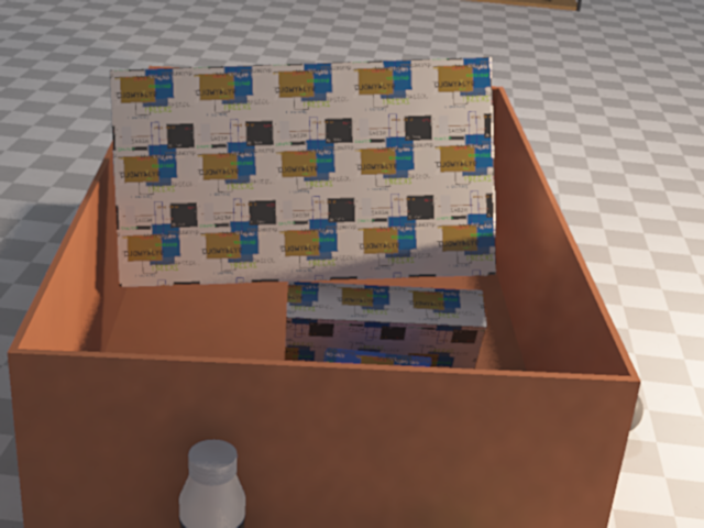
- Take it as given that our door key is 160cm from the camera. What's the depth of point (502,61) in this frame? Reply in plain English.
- 190.8cm from the camera.
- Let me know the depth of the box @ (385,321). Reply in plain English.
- 88.7cm or so.
